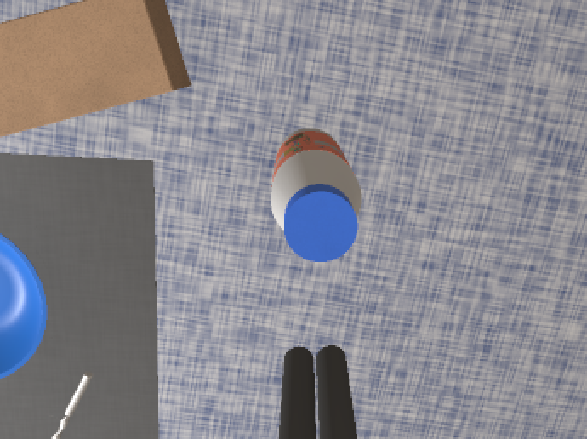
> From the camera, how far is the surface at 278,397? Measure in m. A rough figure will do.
It's roughly 0.4 m from the lens.
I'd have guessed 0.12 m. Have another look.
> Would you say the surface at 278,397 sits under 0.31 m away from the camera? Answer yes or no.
No
